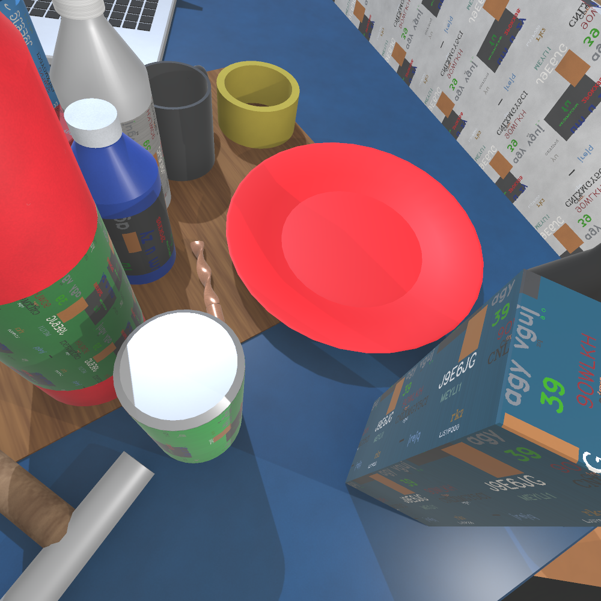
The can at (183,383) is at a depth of 19.7cm.
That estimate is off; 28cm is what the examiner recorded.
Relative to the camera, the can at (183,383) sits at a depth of 28cm.
